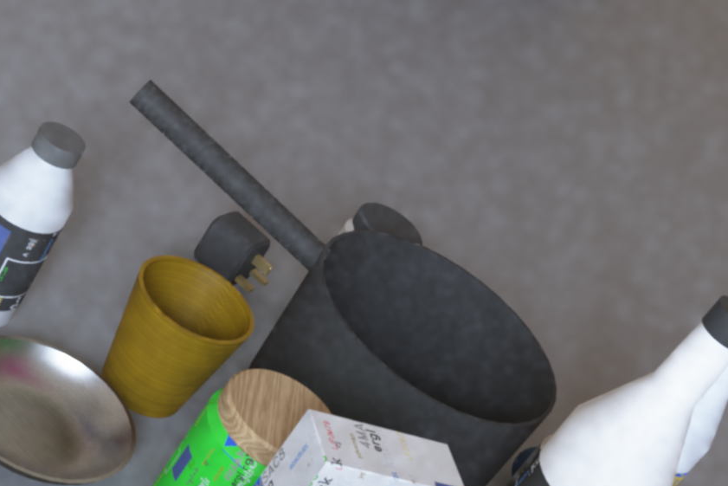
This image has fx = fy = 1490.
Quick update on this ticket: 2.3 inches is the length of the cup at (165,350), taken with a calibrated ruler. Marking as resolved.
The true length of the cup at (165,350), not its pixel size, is 2.3 inches.
